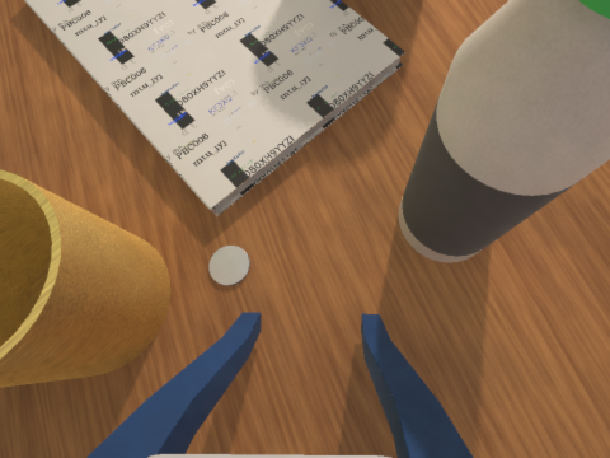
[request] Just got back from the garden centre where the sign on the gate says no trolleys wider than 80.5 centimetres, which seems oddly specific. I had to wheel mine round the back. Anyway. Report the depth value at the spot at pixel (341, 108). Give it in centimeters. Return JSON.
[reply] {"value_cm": 21.6}
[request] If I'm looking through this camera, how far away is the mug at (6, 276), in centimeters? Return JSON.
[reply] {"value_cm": 18.9}
